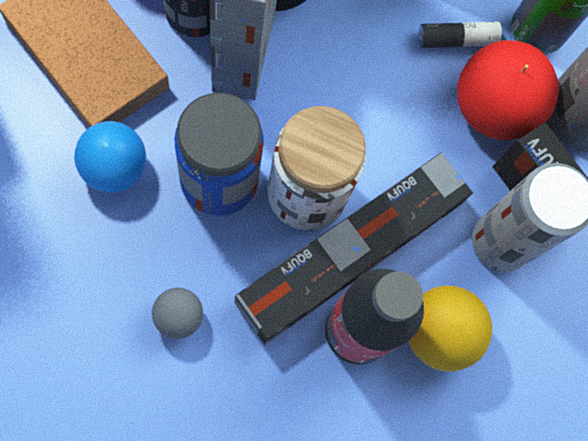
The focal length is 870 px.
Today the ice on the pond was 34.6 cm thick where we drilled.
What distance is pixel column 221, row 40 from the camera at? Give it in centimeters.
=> 65.3 cm
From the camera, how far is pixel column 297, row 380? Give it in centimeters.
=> 69.1 cm
